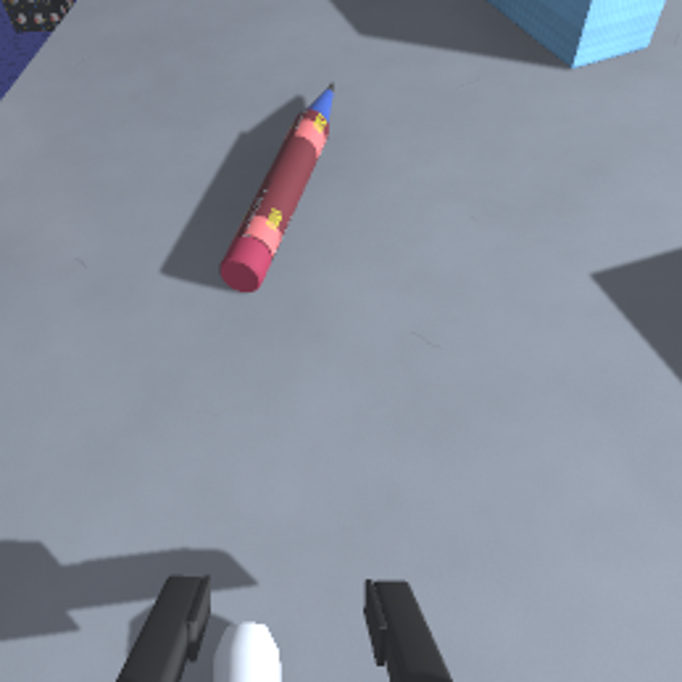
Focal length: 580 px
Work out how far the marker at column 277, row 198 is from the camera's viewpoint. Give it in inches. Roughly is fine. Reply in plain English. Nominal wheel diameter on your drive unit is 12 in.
Somewhere near 10 in.
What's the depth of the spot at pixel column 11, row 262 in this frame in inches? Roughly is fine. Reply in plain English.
Approximately 10 in.
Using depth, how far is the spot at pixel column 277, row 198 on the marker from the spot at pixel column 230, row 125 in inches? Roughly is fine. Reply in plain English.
My estimate is 4 in.
